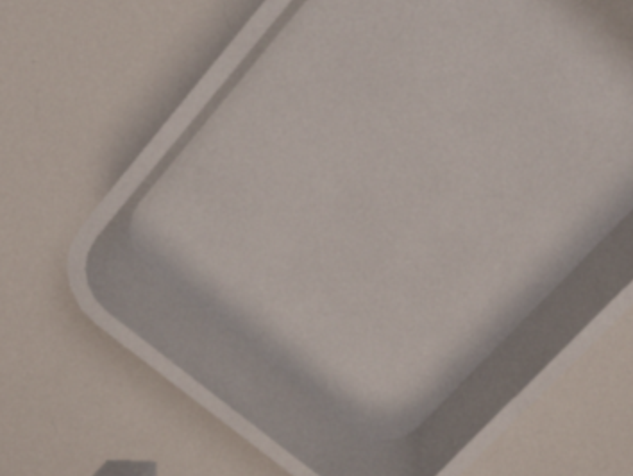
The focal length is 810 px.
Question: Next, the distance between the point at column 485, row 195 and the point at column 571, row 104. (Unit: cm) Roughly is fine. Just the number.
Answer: 5

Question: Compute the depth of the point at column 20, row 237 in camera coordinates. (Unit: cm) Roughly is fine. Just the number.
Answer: 34

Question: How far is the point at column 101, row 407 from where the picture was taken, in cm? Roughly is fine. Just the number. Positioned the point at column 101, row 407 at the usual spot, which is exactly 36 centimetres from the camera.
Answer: 36

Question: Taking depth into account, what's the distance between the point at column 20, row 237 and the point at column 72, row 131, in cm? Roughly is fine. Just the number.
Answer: 5

